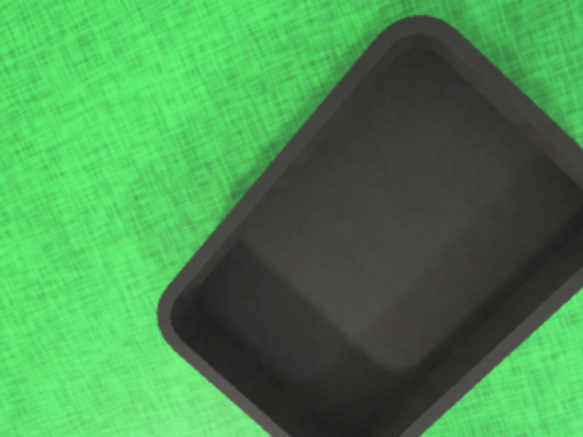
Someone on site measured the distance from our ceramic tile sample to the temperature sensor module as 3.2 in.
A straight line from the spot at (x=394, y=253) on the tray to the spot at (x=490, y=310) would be 1.9 in long.
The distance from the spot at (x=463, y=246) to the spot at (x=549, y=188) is 1.6 in.
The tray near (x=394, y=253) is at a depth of 8.1 in.
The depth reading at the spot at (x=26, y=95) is 9.4 in.
